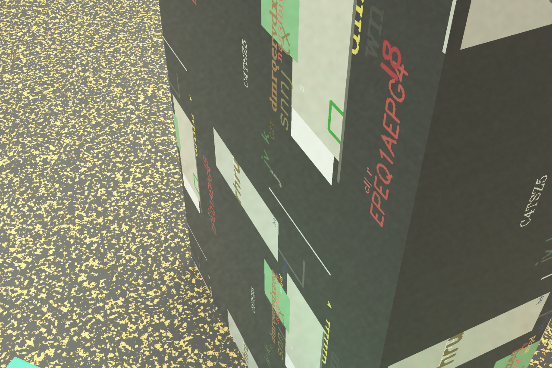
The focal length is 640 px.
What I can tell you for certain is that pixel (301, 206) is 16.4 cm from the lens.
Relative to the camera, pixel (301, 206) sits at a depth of 16.4 cm.
